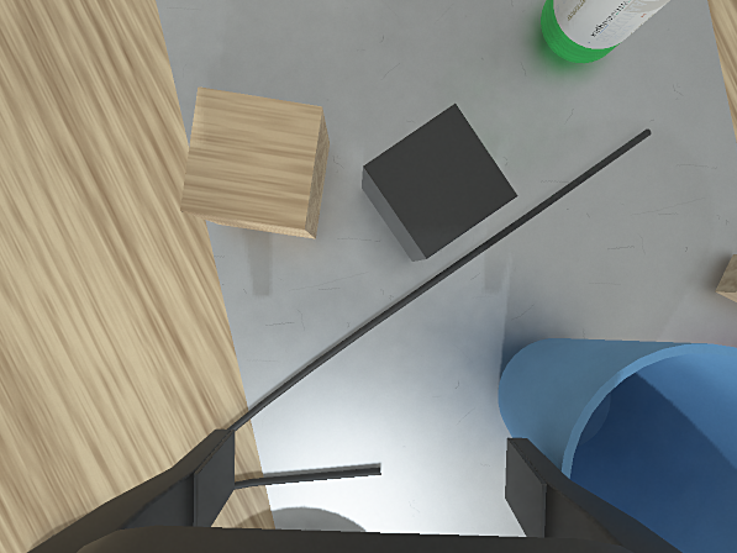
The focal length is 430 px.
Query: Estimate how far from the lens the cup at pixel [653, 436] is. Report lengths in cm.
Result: 19.9 cm
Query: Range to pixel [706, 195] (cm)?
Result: 23.3 cm
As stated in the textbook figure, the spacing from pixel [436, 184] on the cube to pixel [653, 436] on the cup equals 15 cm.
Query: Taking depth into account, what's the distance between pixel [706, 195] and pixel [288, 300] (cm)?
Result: 22.6 cm
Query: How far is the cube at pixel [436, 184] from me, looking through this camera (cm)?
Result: 17.6 cm
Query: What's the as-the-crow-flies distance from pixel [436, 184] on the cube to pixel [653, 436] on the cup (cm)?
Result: 15 cm
